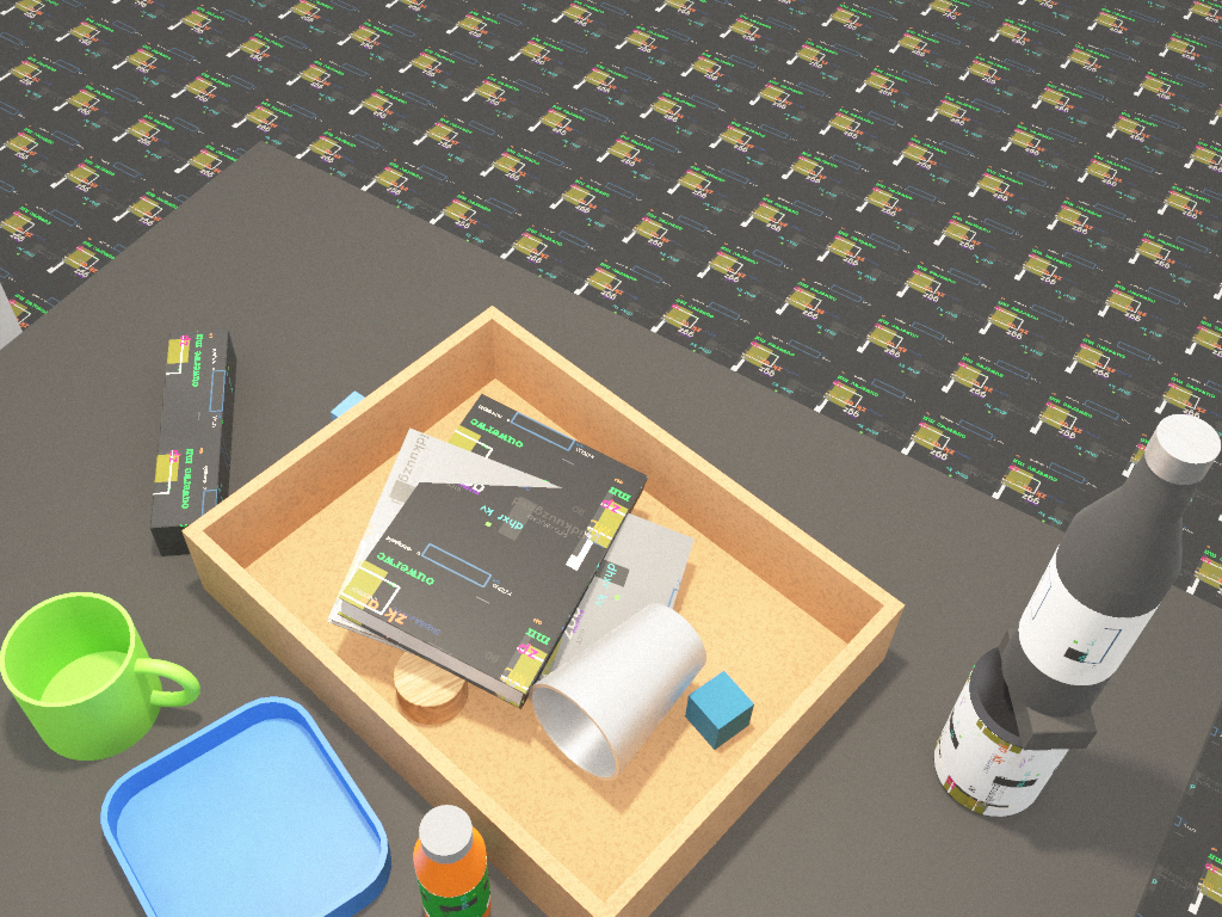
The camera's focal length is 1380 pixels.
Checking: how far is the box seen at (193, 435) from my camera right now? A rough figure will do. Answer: 105 cm
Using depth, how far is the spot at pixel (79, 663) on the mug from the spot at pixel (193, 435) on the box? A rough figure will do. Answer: 19 cm
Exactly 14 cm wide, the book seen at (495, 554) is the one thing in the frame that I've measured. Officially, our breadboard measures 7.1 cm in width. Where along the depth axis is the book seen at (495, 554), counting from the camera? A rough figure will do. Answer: 95 cm
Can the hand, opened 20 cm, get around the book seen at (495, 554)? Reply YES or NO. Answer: YES
